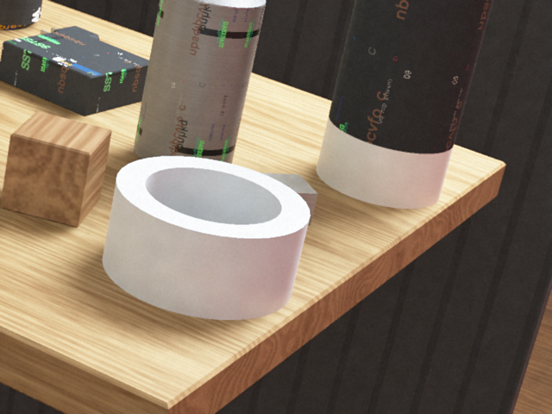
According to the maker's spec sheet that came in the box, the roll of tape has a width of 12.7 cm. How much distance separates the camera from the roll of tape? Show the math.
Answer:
Actual size ≈ 12.7 cm (as stated)
Edges: (108, 221), (299, 255)
Size in pixels = √((299 - 108)² + (255 - 221)²) = 194 px
Focal length ≈ 1420 px
Depth = focal length × actual size / size in pixels = 1420 × 12.7 / 194 = 93.0 cm
